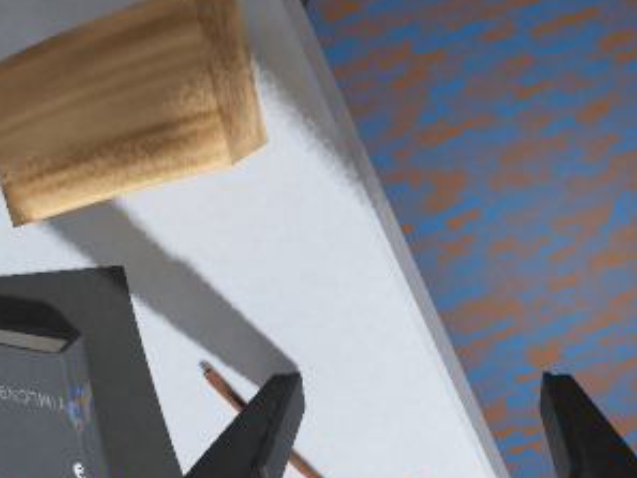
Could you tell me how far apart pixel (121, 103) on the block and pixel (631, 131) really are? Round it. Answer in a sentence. From pixel (121, 103) on the block to pixel (631, 131) it is 40 inches.
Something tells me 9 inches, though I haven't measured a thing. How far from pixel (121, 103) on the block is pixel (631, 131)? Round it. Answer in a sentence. The 3D distance between pixel (121, 103) on the block and pixel (631, 131) comes to 40 inches.
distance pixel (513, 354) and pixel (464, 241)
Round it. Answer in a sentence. A string stretched from pixel (513, 354) to pixel (464, 241) would measure 10 inches.
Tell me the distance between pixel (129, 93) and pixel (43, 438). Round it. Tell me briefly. Straight-line distance, pixel (129, 93) to pixel (43, 438): 4 inches.
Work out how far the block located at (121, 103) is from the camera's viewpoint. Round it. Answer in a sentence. Measured from the camera, the block located at (121, 103) is 4 inches away.
